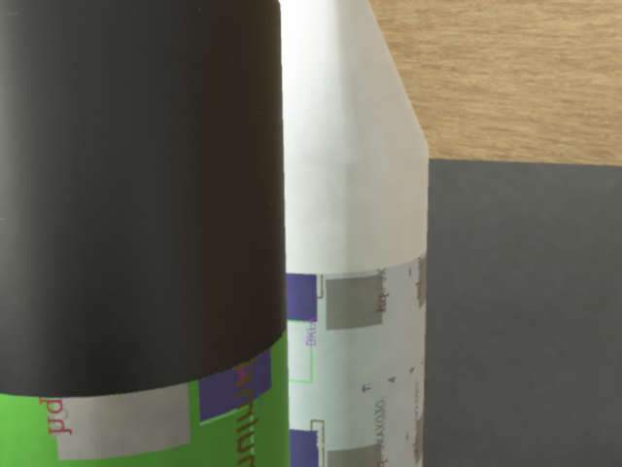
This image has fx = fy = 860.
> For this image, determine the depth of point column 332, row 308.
28.1 centimeters
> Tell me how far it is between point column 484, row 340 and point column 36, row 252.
50.9 centimeters
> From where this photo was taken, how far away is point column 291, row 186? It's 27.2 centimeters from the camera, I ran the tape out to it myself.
27.2 centimeters
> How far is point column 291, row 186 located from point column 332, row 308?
4.2 centimeters
